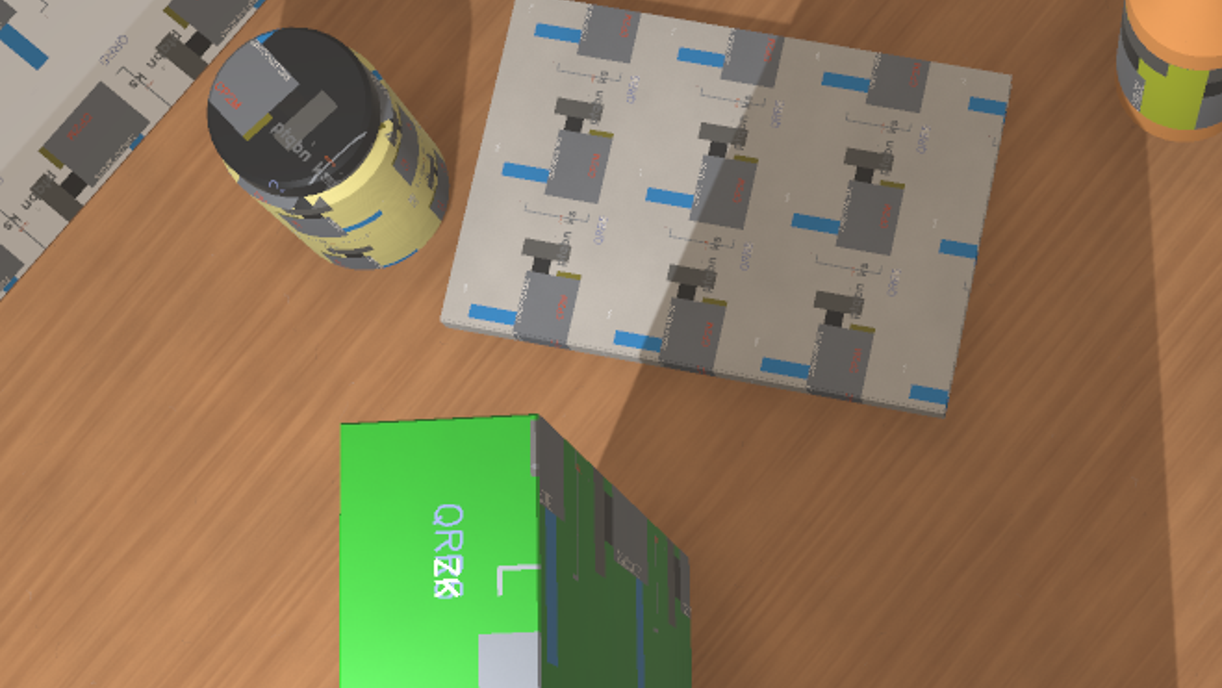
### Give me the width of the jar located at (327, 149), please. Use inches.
2.8

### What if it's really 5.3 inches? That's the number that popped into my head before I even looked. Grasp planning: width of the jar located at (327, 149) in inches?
2.8

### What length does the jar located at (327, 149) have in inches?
4.7

